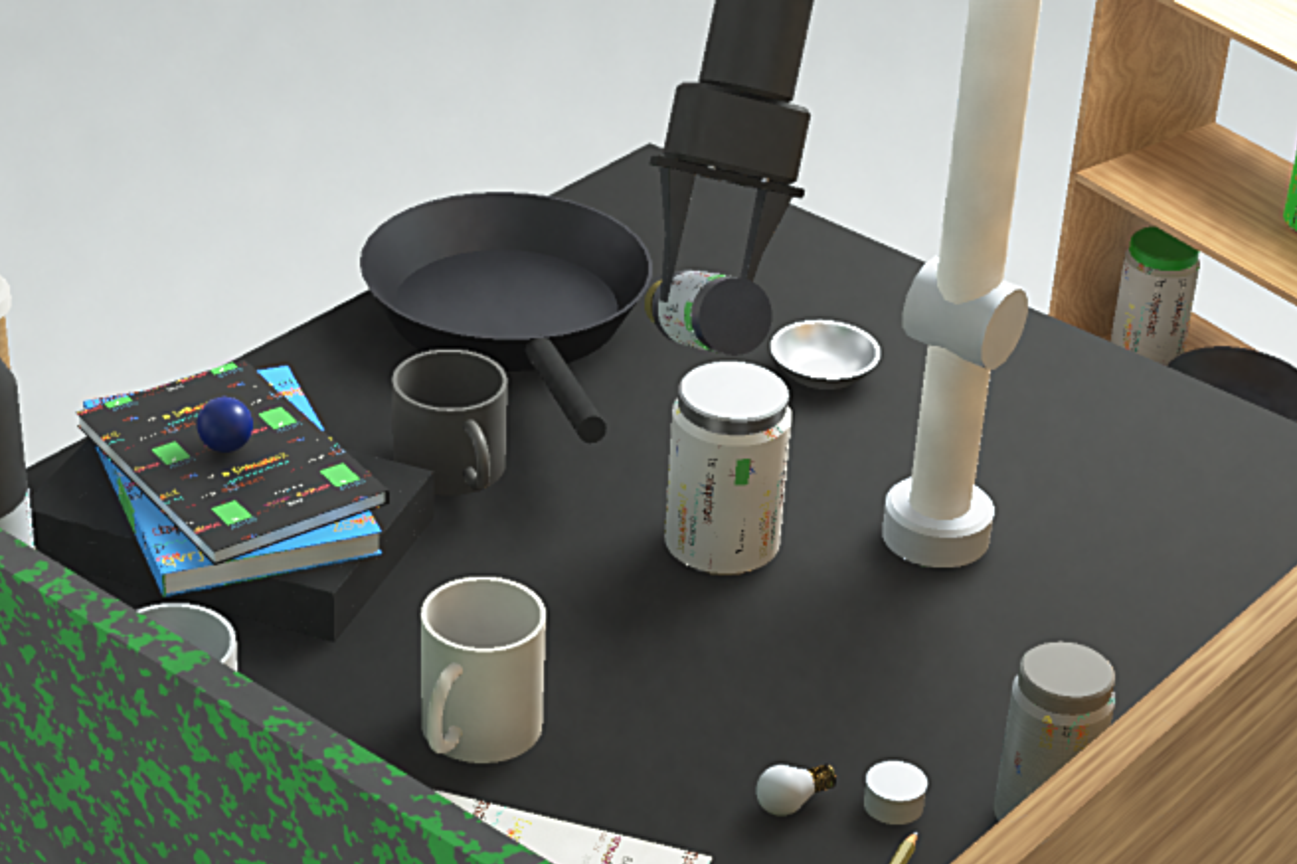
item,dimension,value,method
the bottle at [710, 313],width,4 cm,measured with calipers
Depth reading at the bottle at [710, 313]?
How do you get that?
Physical size = 4.0 cm (given)
Opposite edges: (700, 347), (715, 273)
Size in pixels = √((715 - 700)² + (347 - 273)²) = 76 px
Focal length ≈ 2850 px
Distance = focal length × physical size / size in pixels = 2850 × 4.0 / 76 = 150.0 cm
